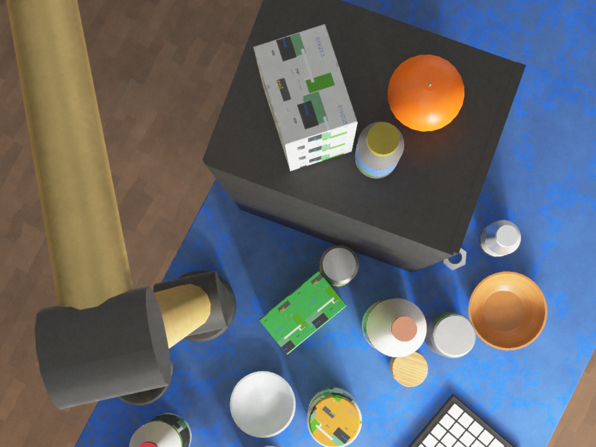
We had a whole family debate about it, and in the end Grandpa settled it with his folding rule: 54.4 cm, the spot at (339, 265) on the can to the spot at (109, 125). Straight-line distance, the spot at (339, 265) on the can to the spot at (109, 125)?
54.4 cm
